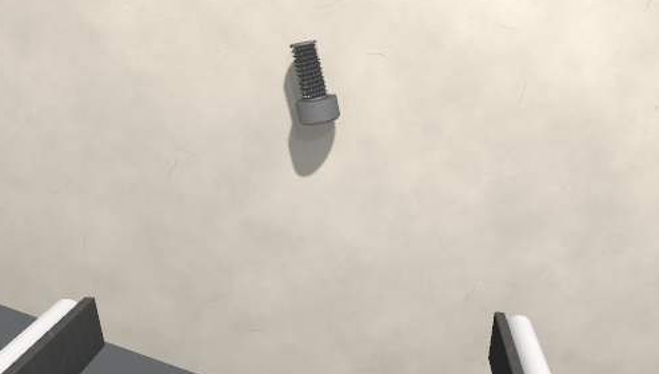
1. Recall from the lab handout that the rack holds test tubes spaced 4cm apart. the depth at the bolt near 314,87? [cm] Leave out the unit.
38.1
